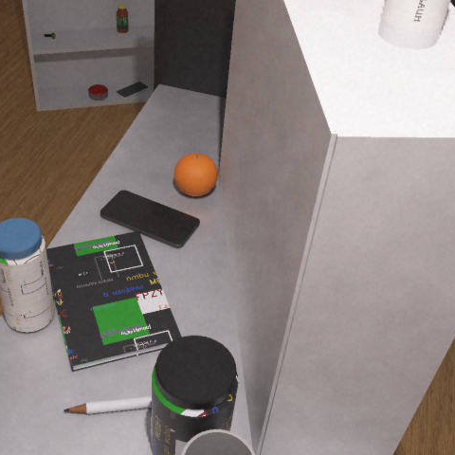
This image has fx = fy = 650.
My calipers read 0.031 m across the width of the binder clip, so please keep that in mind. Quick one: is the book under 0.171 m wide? Yep
